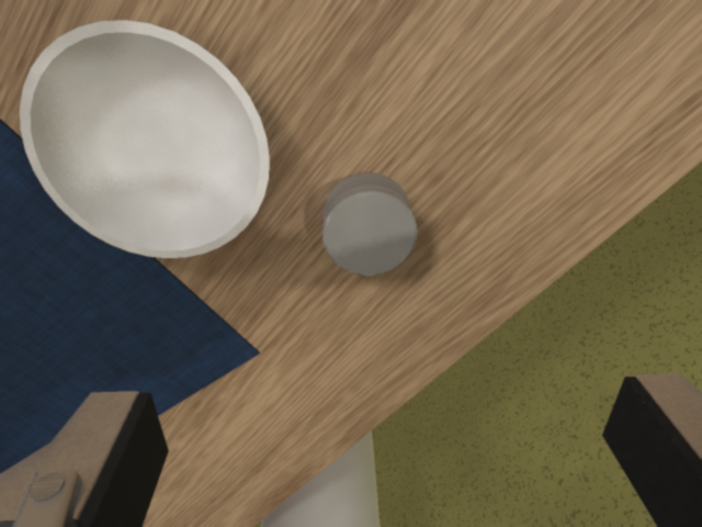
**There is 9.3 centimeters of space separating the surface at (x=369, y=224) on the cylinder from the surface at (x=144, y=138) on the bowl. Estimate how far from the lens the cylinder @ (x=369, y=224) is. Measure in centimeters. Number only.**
18.2

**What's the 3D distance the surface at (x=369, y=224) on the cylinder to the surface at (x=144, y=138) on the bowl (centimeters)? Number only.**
9.3

